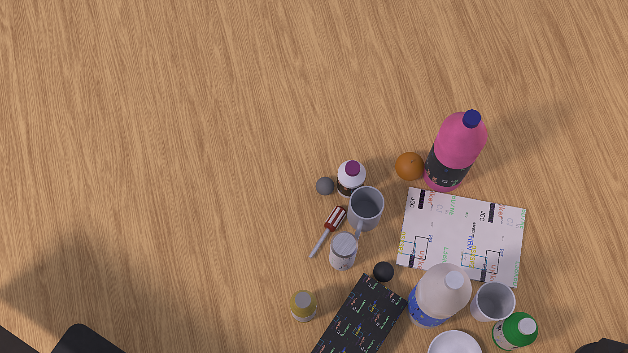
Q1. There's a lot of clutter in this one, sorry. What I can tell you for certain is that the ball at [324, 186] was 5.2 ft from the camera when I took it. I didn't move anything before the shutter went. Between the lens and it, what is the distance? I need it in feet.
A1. The camera is 5.2 ft from the ball at [324, 186].

